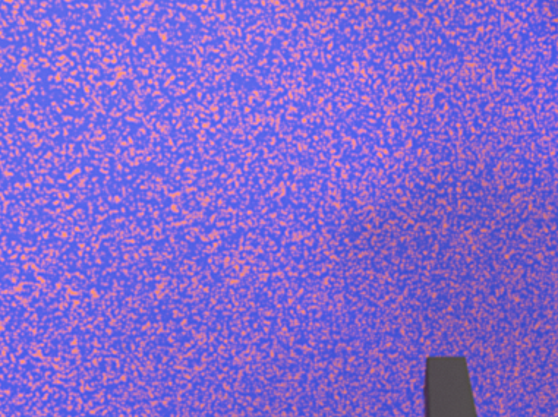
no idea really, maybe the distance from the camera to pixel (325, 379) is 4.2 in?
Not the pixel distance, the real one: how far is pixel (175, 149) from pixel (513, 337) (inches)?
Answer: 6.5 in.
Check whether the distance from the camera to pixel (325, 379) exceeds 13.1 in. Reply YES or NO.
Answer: NO.
